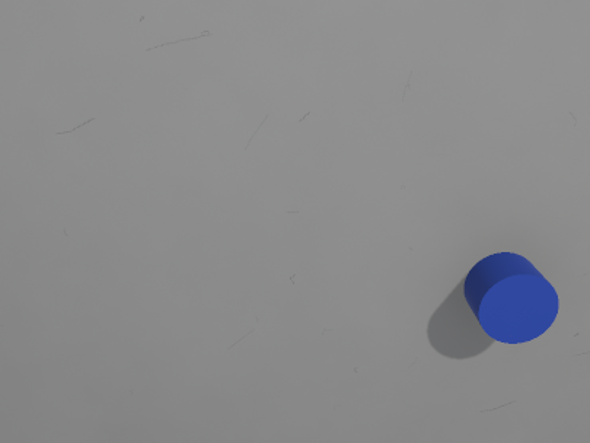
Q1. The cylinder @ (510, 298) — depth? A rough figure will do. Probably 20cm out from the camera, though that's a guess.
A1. Around 22cm.

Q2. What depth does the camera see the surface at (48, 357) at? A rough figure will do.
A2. 26cm, roughly.

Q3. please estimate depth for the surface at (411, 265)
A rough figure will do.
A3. 24cm, roughly.

